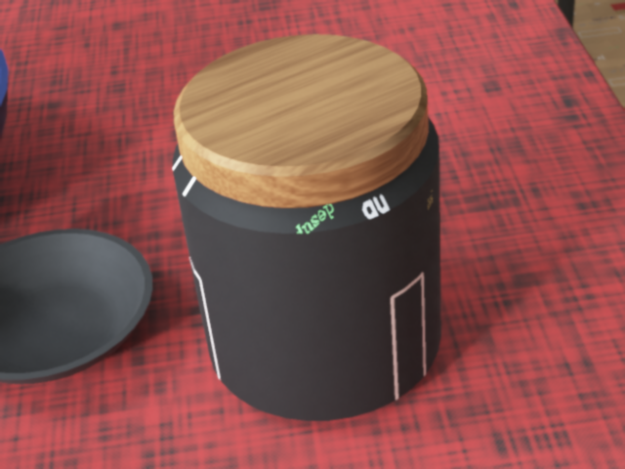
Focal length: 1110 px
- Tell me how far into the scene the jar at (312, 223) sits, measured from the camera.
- 320 mm
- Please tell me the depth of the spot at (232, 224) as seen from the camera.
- 325 mm
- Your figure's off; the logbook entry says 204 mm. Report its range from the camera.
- 204 mm
